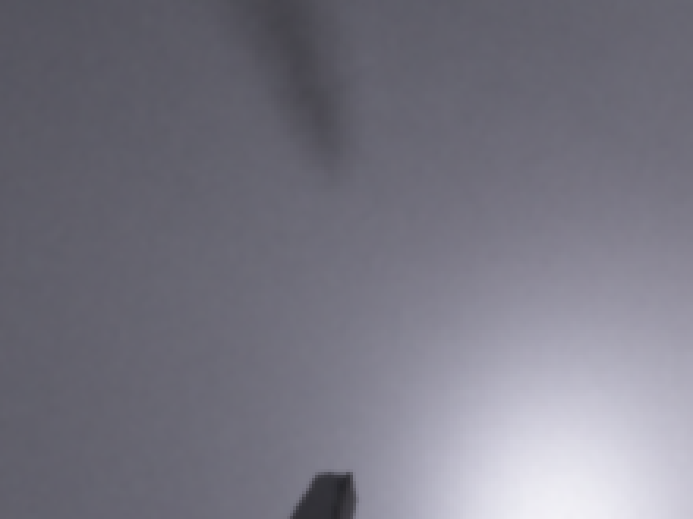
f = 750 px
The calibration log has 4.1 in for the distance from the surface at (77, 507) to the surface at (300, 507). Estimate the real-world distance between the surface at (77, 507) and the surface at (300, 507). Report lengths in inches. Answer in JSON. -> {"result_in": 4.1}
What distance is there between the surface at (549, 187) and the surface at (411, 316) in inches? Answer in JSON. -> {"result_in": 1.4}
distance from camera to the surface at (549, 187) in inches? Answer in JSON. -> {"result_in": 5}
